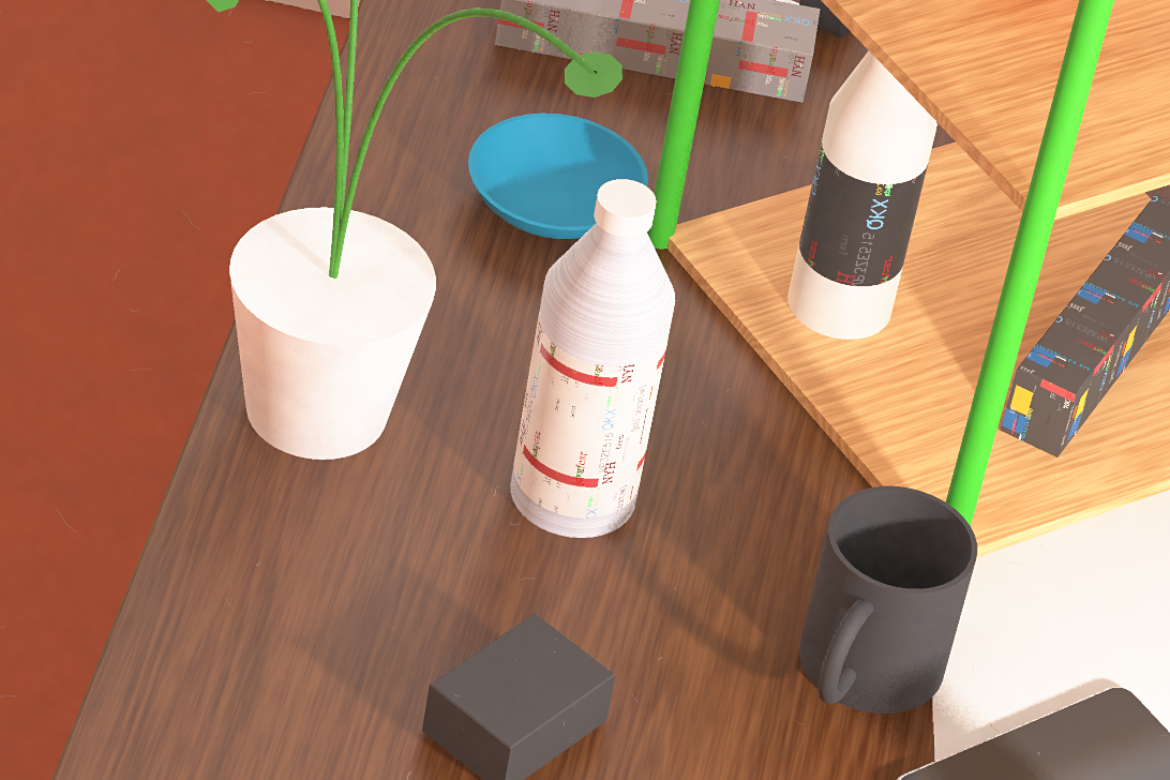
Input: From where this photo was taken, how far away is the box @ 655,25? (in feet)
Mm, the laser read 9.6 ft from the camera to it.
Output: That's 9.6 ft.
